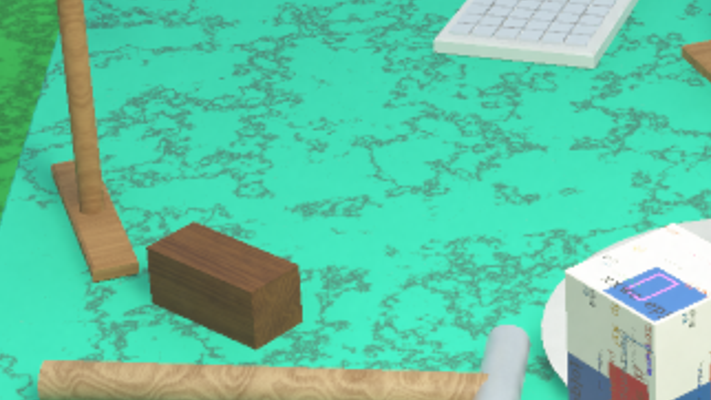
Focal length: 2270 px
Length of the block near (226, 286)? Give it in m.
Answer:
0.11 m
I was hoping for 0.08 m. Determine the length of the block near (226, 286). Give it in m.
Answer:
0.11 m
